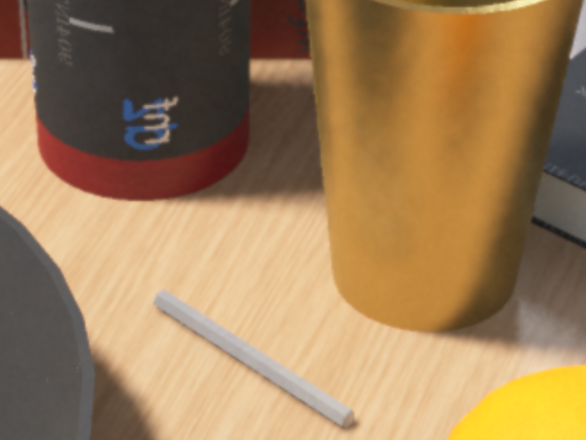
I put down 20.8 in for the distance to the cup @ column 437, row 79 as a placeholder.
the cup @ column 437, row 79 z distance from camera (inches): 21.3
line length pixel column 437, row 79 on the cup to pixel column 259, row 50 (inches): 6.9
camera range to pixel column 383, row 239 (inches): 23
